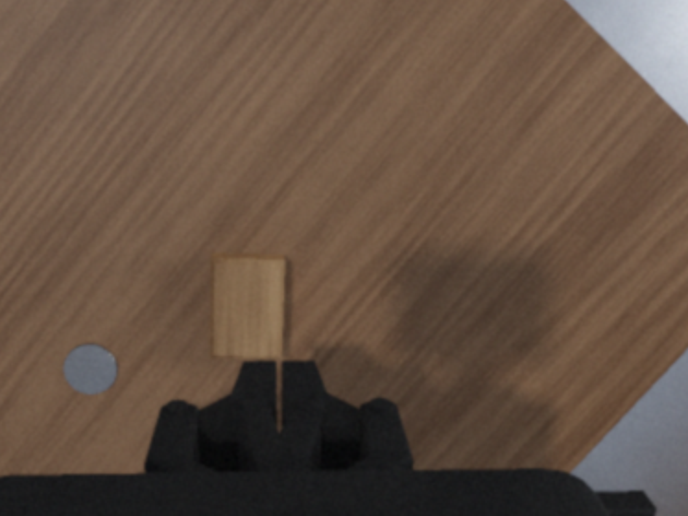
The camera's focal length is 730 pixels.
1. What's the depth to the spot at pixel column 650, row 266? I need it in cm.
27
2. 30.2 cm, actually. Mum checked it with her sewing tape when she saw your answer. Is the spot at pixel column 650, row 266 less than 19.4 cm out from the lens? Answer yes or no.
No
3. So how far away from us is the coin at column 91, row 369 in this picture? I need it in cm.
27.6
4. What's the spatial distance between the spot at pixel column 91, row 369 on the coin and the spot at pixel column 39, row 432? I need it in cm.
3.5
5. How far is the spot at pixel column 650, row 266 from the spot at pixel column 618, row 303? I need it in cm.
1.9
